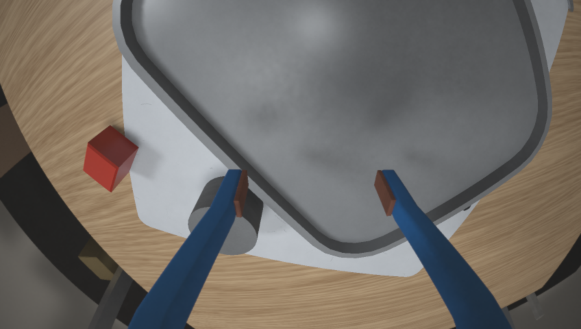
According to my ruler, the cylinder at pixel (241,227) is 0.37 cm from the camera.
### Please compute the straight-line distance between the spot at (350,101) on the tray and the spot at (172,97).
Looks like 10.3 cm.

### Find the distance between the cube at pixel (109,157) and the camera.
Estimated at 13.9 cm.

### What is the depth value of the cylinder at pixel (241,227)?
That 0.37 cm doesn't fit this picture. I'd estimate 15.7 cm.

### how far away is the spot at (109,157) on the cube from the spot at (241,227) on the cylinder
10.3 cm

